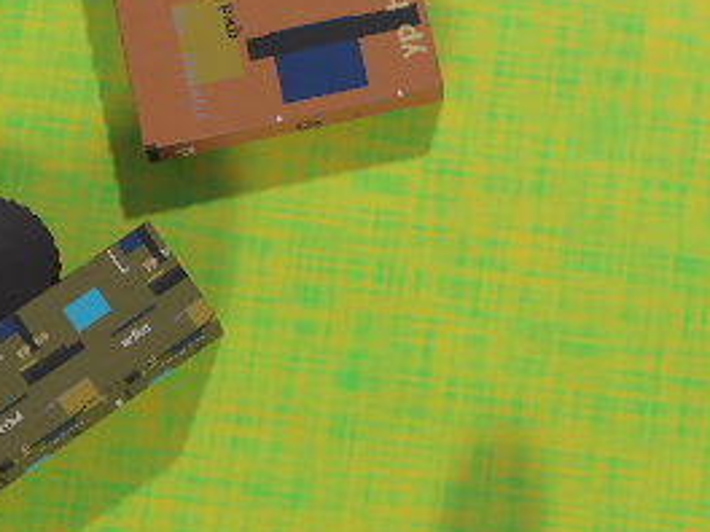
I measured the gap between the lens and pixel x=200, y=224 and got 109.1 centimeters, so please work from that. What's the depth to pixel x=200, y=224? 109.1 centimeters
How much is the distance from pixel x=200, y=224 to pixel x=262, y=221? 2.8 centimeters
